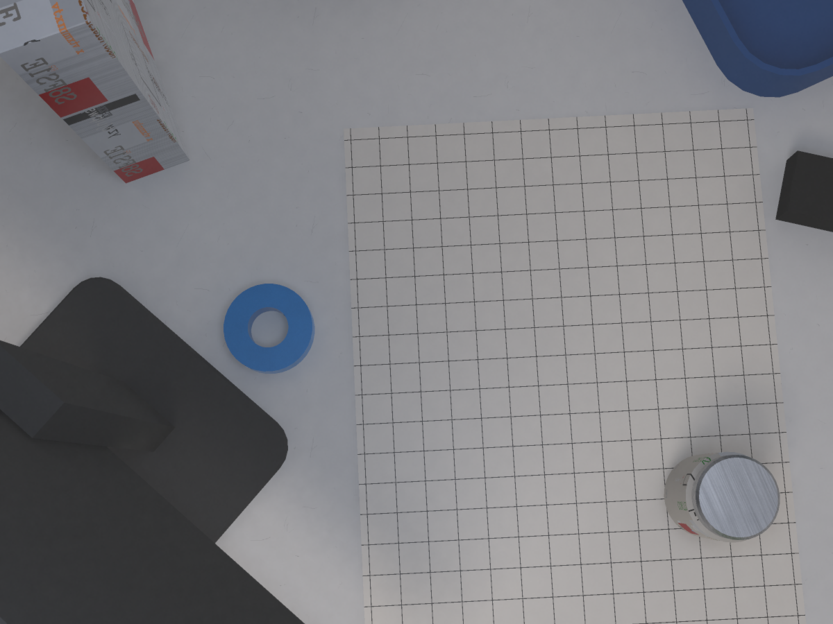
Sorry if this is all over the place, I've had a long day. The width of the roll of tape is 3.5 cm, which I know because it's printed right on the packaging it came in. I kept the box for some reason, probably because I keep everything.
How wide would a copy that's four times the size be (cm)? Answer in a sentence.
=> Going by the figure you gave, it's 14 cm.
